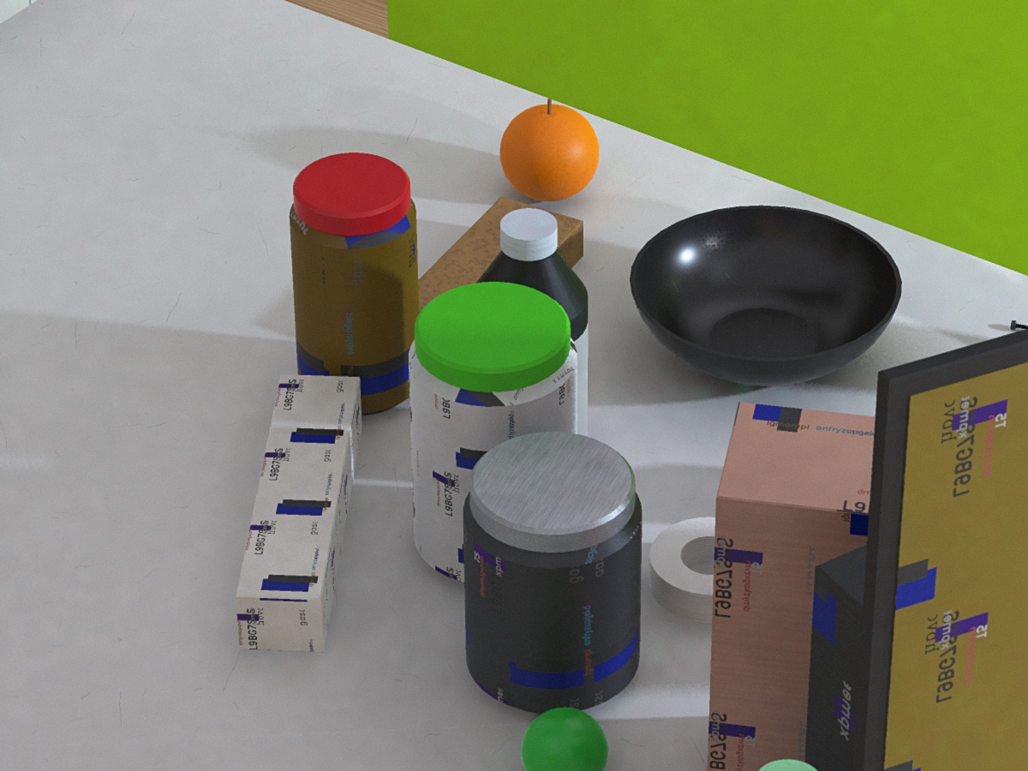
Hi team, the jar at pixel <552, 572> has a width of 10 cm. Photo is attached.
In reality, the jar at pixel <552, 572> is 10 cm wide.
